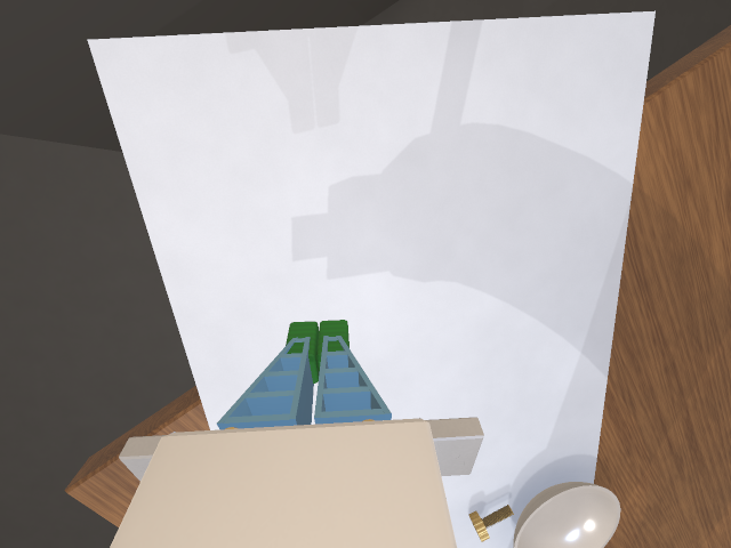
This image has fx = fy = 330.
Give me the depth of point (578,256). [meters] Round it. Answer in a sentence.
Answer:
Seen from the camera, point (578,256) lies at a depth of 0.22 m.
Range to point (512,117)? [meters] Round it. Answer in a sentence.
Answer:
The depth of point (512,117) is 0.19 m.
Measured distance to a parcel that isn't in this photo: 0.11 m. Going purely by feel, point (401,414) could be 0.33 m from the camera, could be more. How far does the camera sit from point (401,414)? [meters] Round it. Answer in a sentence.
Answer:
The depth at point (401,414) is 0.23 m.
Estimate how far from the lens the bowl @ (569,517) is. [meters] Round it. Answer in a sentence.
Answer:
In camera coordinates, the bowl @ (569,517) has a depth of 0.3 m.
